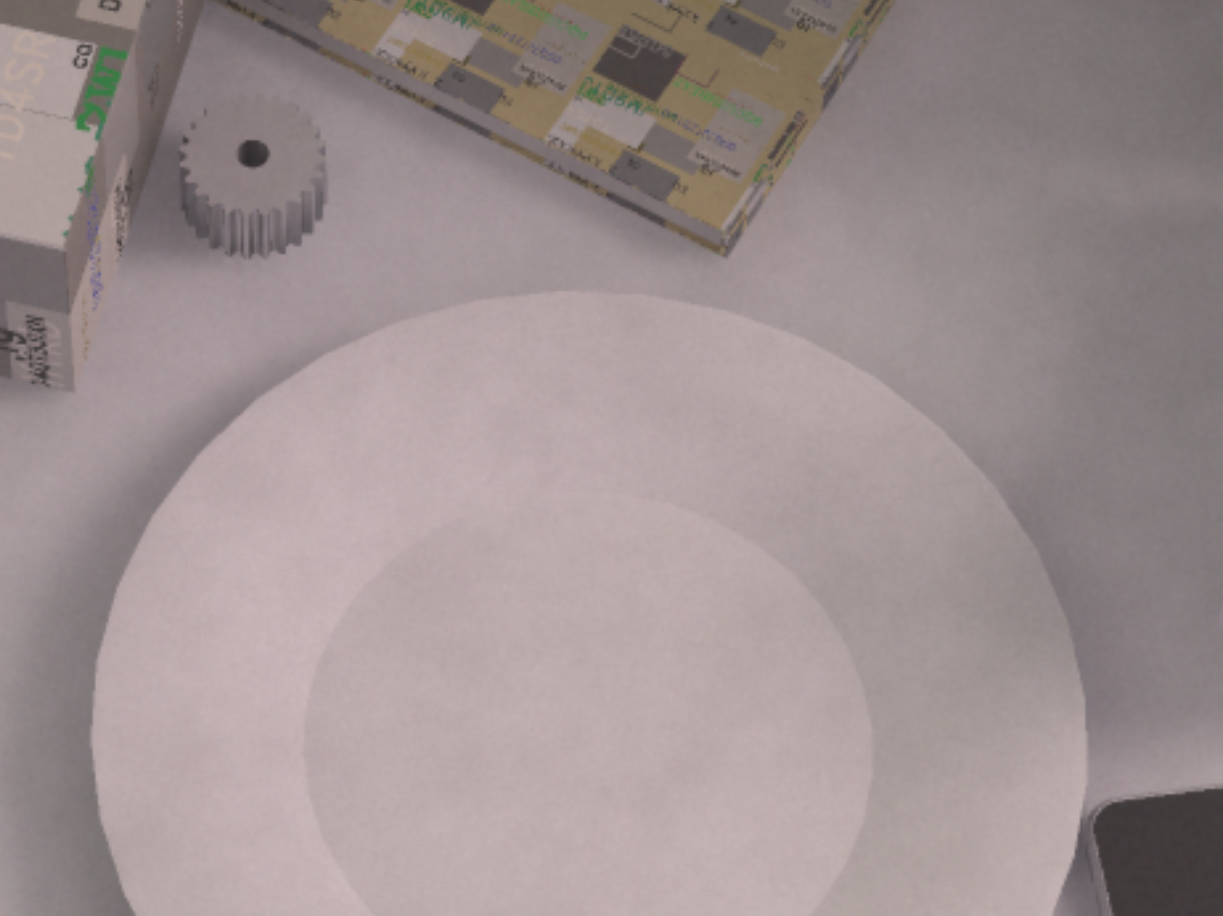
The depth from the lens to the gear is 1.6 meters.
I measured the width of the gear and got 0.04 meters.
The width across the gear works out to 0.04 meters.
